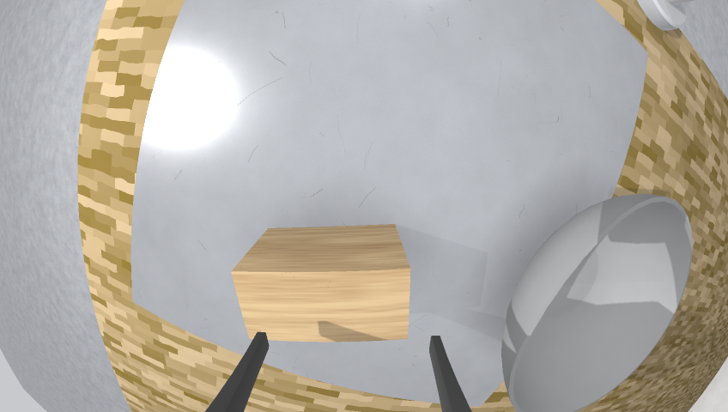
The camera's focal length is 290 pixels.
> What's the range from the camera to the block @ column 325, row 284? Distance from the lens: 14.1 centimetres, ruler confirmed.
14.1 centimetres
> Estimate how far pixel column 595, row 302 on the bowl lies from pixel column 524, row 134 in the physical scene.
19.5 centimetres
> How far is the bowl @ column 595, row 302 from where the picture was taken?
22.2 centimetres
